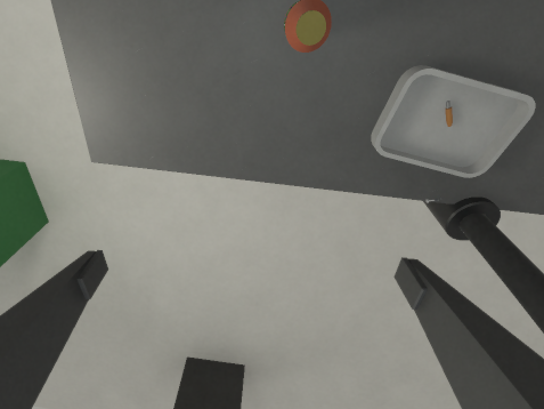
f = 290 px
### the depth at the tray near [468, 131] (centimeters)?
52 centimeters

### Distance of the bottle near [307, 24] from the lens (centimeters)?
32 centimeters

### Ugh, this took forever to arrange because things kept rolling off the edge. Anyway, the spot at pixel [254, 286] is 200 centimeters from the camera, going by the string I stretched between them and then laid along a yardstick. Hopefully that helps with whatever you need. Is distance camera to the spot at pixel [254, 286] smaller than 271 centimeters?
yep

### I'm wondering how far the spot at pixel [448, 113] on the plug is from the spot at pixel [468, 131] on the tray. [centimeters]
5 centimeters

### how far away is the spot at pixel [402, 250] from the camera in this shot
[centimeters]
181 centimeters

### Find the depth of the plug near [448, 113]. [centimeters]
49 centimeters

